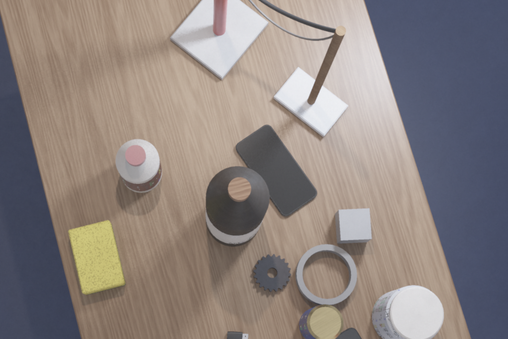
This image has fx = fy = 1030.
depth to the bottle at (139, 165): 1.52 meters
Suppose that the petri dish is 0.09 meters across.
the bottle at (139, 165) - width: 0.06 meters
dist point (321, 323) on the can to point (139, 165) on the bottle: 0.35 meters
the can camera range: 1.49 meters
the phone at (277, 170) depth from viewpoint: 1.65 meters
